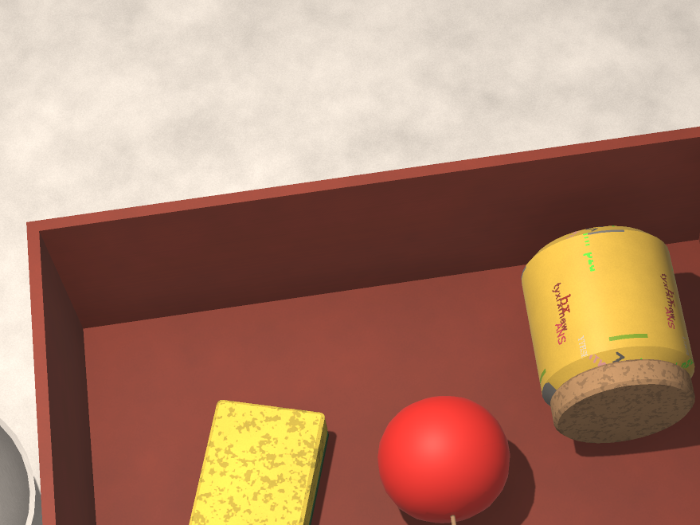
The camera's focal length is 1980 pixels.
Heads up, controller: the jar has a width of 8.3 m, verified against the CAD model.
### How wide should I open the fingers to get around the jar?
I think there's been a mix-up: it looks like 8.3 centimeters, not 8.3 m.

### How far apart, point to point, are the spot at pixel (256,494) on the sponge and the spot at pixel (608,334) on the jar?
21.1 centimeters.

